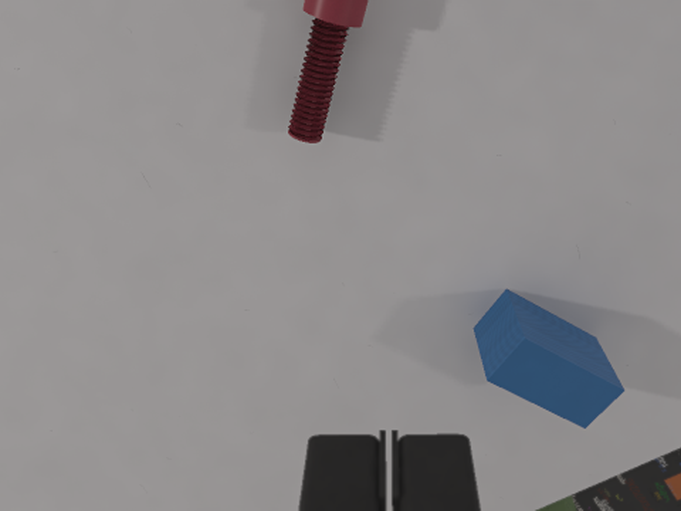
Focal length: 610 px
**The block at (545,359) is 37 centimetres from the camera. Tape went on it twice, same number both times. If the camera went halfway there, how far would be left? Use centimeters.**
18.5

